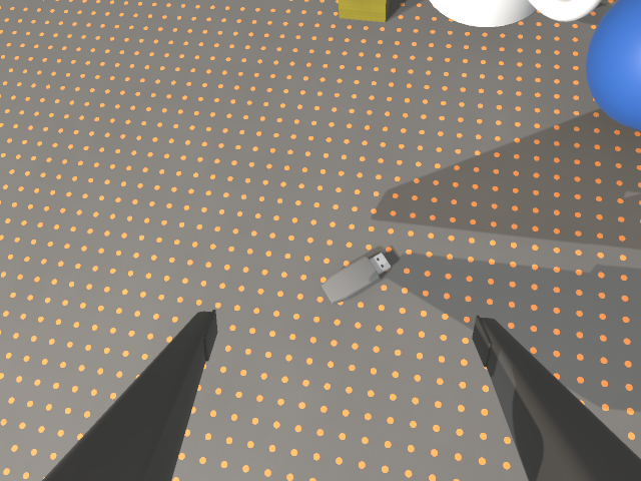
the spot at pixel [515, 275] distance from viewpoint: 22.2 centimetres
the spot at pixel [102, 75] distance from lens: 28.7 centimetres
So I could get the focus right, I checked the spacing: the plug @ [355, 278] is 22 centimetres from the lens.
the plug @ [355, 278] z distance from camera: 22 centimetres
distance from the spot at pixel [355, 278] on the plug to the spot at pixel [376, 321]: 2.1 centimetres
